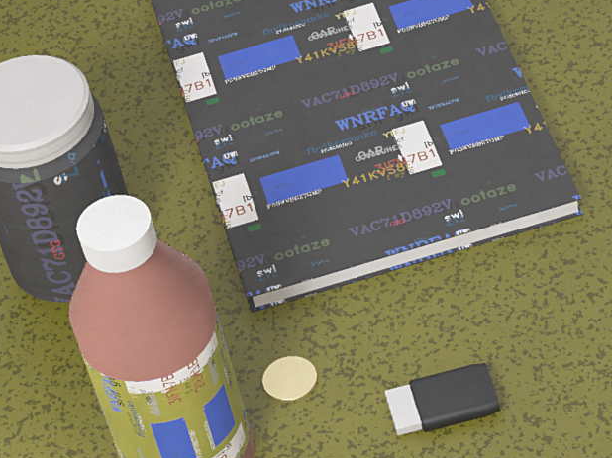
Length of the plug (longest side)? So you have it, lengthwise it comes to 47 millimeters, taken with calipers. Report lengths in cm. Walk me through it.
Actual size = 4.7 cm, as given
Answer: 4.7 cm
